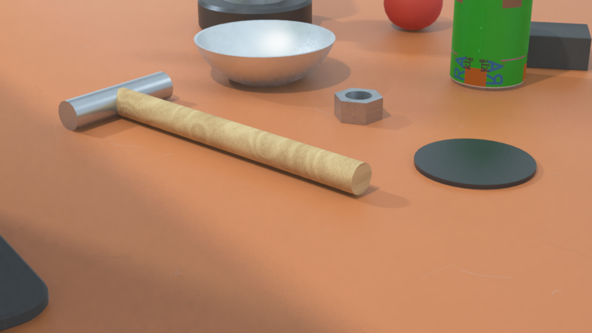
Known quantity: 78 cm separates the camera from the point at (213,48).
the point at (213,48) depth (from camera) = 78 cm
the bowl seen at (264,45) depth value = 80 cm
